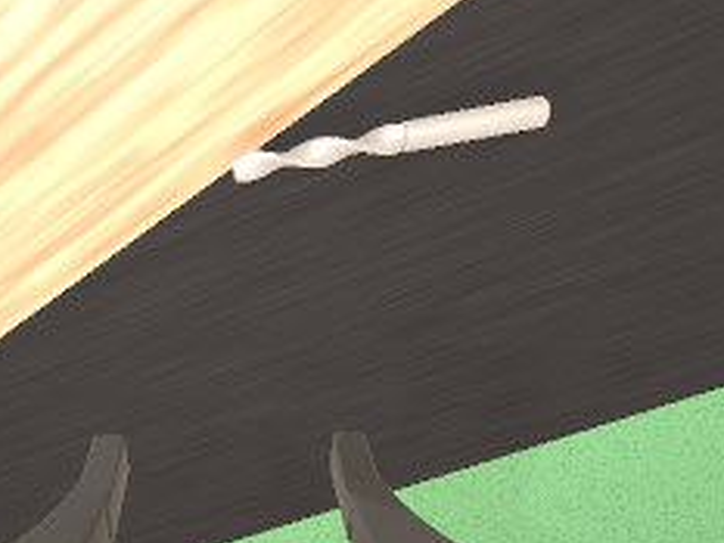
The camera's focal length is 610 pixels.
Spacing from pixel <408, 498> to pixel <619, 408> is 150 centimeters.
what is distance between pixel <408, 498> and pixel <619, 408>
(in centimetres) 150
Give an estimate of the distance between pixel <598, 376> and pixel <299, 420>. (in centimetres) 18
